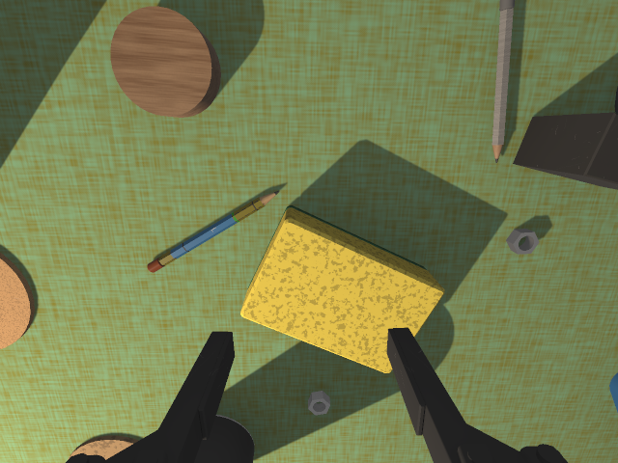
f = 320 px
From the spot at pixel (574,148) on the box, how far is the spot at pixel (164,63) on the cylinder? About 22.1 centimeters.
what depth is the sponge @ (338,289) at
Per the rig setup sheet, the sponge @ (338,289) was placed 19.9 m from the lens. I think there's been a mix-up: it looks like 19.9 centimeters, not 19.9 m.
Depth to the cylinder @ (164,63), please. About 17 centimeters.
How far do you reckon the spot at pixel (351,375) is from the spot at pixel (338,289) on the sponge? About 10.6 centimeters.
